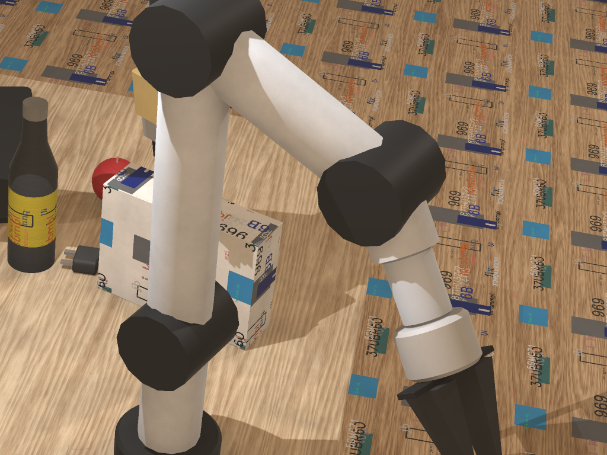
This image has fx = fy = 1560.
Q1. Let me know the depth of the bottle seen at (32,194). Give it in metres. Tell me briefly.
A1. It's about 1.91 m away.

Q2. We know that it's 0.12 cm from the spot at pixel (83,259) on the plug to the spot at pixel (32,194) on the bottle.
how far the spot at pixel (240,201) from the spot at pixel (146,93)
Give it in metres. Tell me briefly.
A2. Somewhere around 0.5 m.

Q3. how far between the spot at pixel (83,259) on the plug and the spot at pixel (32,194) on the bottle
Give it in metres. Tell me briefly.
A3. Roughly 0.12 m. The 0.12 cm figure must have the wrong number or unit.

